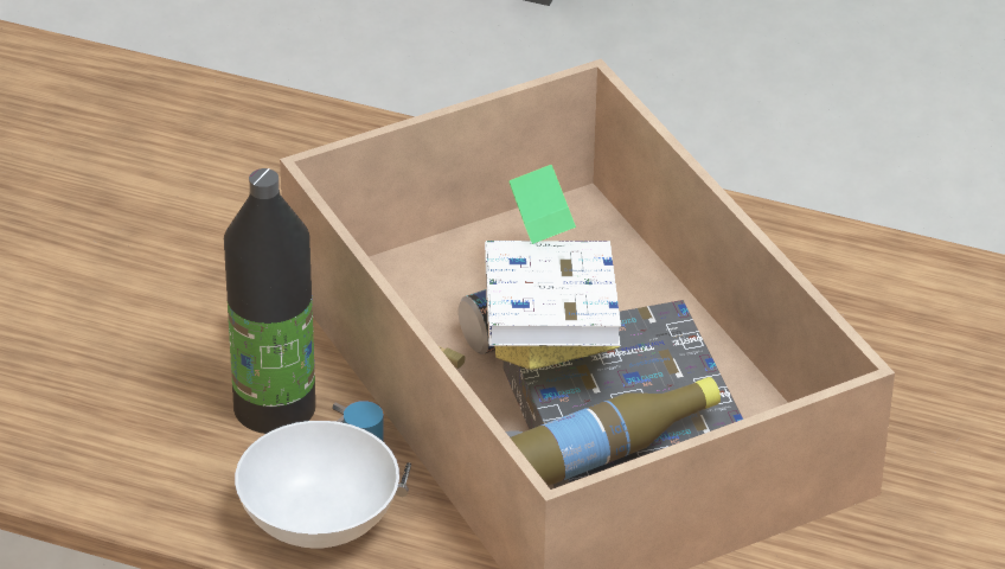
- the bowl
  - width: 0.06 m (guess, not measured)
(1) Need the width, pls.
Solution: 0.16 m
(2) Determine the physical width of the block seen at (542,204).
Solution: 0.05 m
